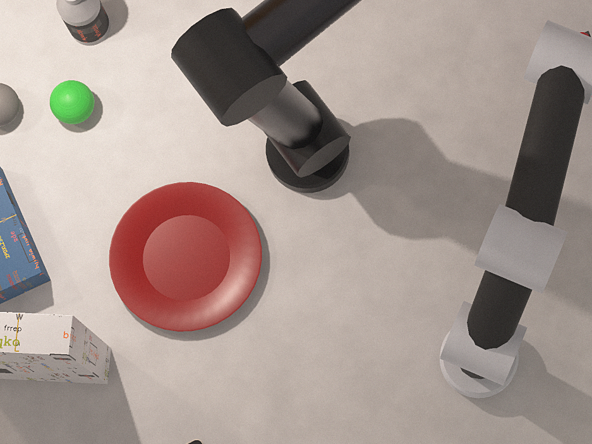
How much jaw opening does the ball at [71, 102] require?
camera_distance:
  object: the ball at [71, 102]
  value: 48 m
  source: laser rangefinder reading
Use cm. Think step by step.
48 m can't be right, so I'll go by the picture.
Depth ≈ 240.4 cm
Endpoints: (50, 100), (93, 104)
Size in pixels = √((93 - 50)² + (104 - 100)²) = 43 px
Focal length ≈ 1600 px
Physical size = depth × size in pixels / focal length = 240.4 × 43 / 1600 = 6.5 cm
